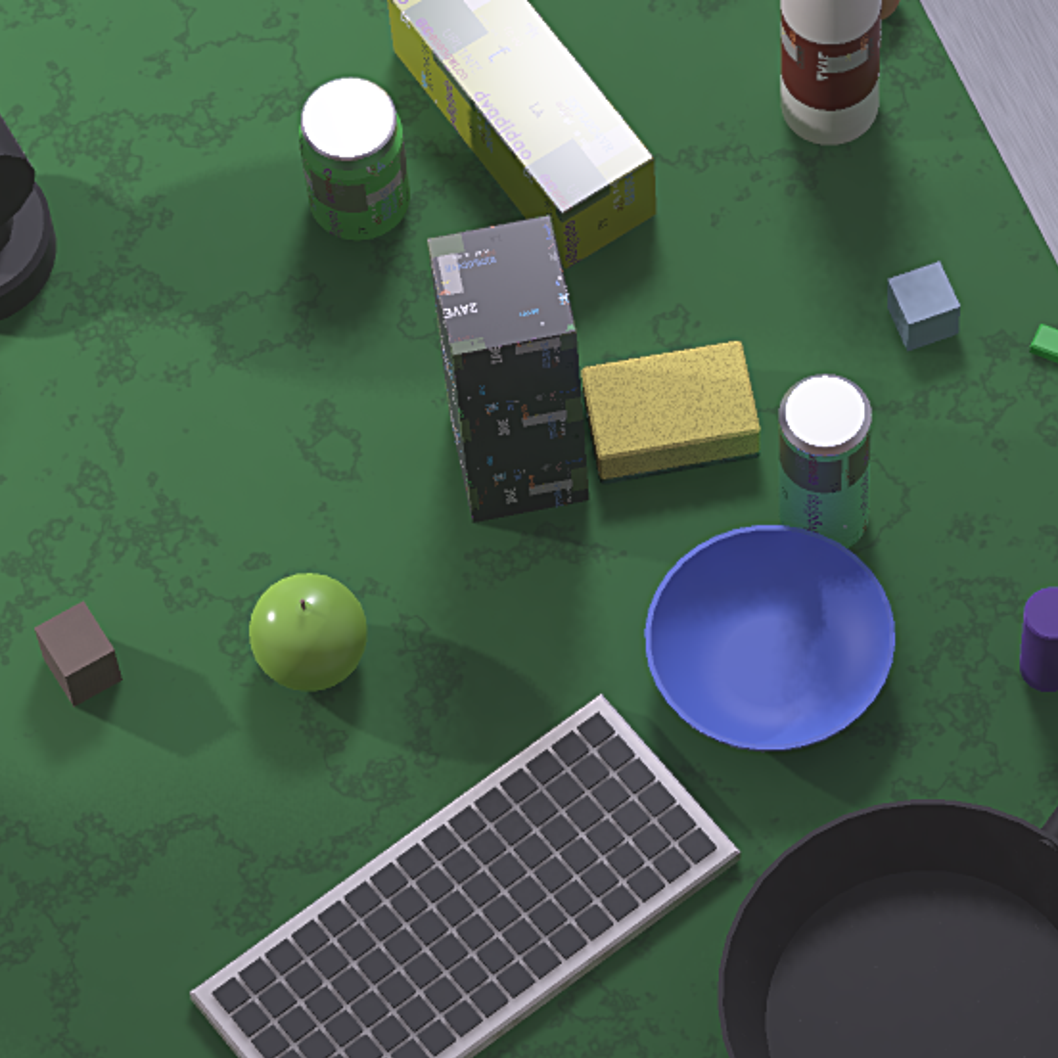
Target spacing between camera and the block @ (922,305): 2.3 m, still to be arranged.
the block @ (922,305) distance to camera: 3.18 m
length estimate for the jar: 0.1 m
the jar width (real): 0.06 m
